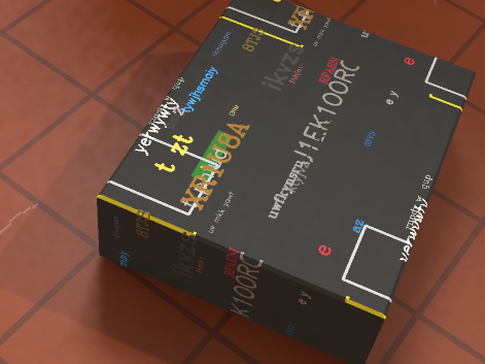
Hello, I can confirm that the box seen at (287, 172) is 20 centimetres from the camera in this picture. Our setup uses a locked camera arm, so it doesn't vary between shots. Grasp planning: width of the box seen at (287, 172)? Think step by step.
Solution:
Depth ≈ 20.0 cm (your figure)
Endpoints: (150, 119), (420, 221)
Size in the image = √((420 − 150)² + (221 − 119)²) = 289 px
Focal length ≈ 910 px
Physical size = depth × size in the image / focal length = 20.0 × 289 / 910 = 6.4 cm
